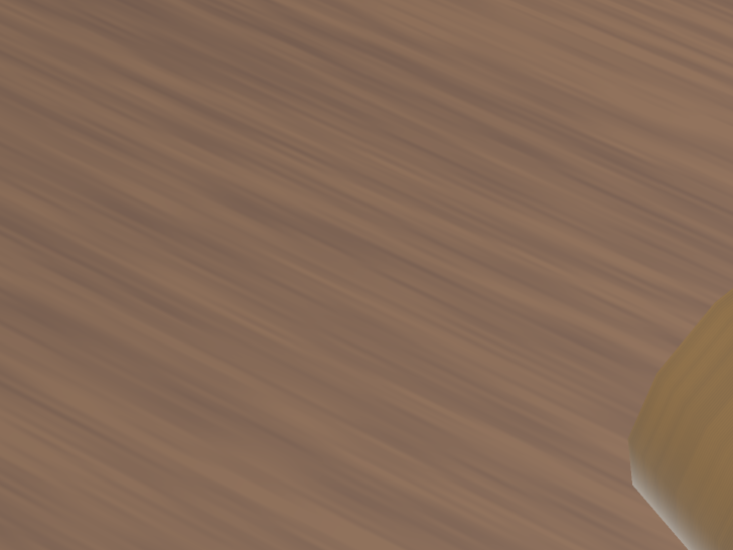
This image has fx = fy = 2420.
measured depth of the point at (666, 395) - 0.436 m
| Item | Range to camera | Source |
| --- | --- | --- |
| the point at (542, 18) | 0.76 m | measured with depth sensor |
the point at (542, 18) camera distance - 0.76 m
